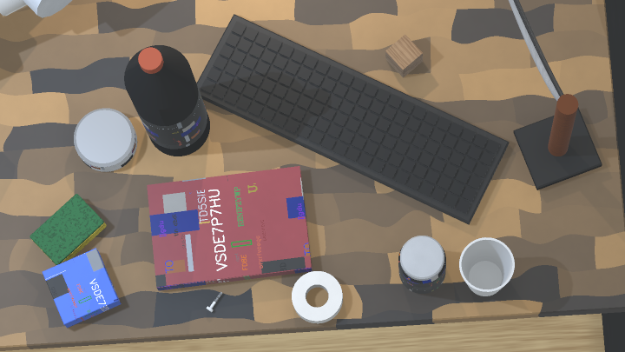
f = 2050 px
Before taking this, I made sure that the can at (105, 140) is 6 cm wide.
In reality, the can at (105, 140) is 6 cm wide.
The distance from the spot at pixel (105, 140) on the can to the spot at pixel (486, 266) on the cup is 41 cm.
